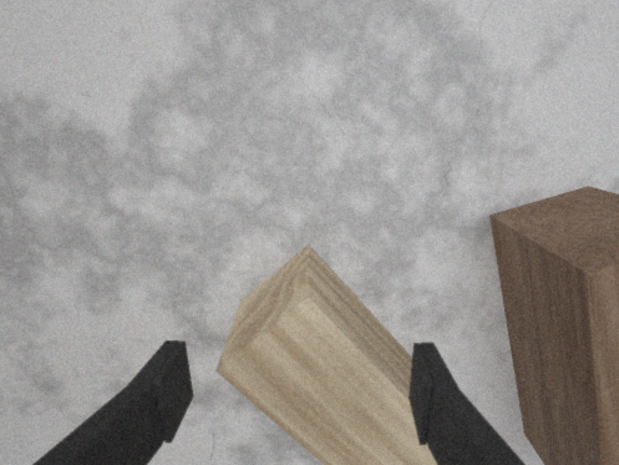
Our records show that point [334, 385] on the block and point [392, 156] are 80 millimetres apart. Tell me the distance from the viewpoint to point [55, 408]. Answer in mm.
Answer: about 176 millimetres
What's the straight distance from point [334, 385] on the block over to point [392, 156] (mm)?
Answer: 80 millimetres
